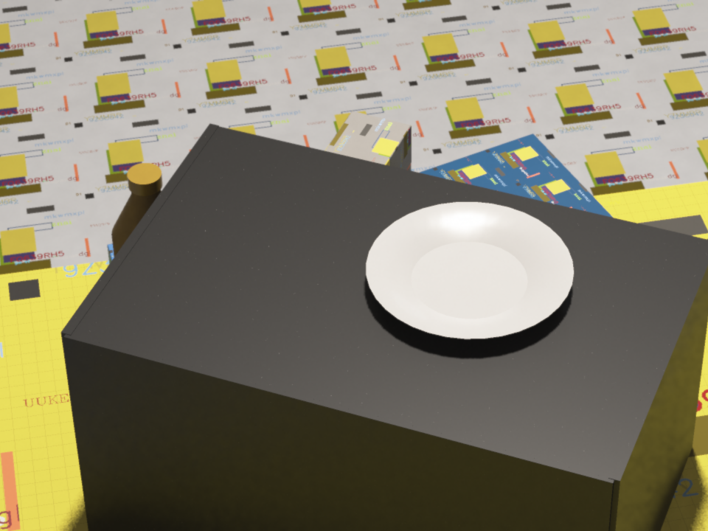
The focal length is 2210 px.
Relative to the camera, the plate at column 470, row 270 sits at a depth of 1.78m.
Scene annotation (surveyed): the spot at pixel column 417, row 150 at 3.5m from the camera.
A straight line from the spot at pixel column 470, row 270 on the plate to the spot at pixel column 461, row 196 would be 0.1m long.
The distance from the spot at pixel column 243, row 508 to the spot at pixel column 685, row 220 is 0.65m.
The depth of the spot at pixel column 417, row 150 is 3.5m.
